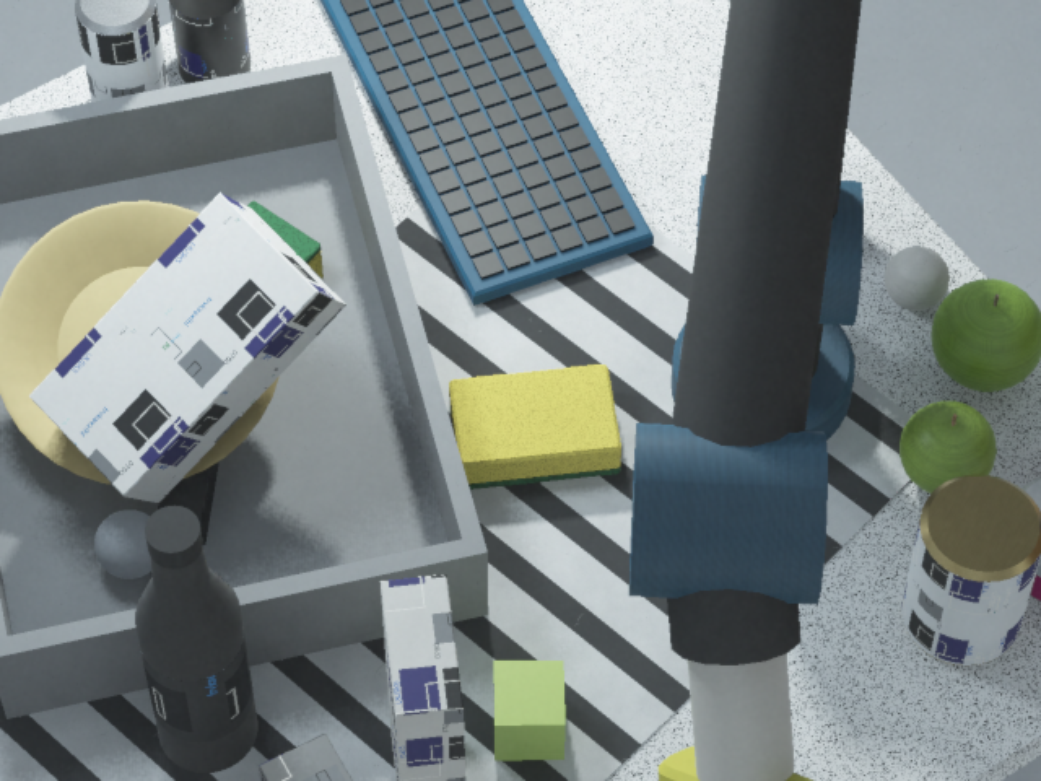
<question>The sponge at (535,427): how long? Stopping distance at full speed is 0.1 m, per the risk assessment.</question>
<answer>Around 0.1 m.</answer>
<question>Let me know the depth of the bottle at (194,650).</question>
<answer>Around 1.71 m.</answer>
